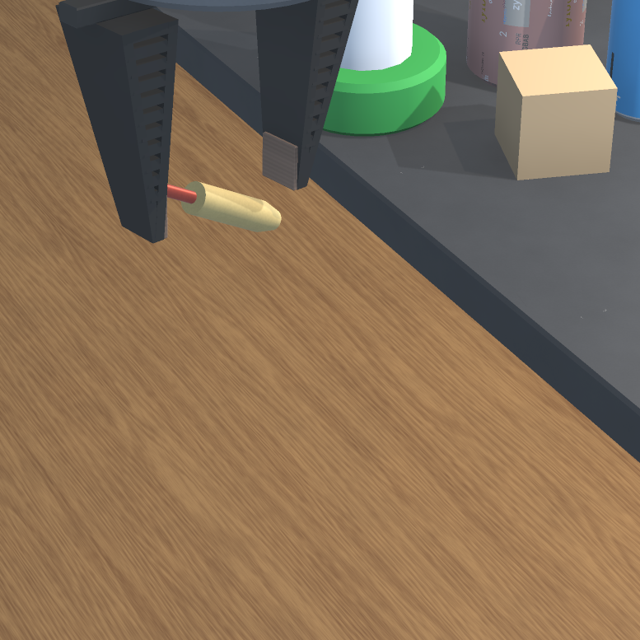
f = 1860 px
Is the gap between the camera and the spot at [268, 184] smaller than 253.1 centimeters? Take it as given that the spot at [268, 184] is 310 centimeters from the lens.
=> no
